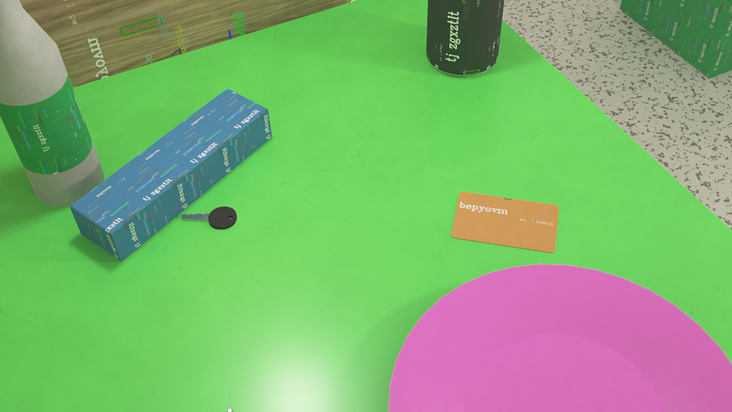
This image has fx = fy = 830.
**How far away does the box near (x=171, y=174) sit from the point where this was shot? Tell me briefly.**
698 millimeters, roughly.

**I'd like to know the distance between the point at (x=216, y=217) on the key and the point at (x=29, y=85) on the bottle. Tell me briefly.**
180 millimeters or so.

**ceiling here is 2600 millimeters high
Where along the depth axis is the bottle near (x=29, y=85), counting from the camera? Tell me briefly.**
Close to 630 millimeters.

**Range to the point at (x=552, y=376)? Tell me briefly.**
That's 594 millimeters.

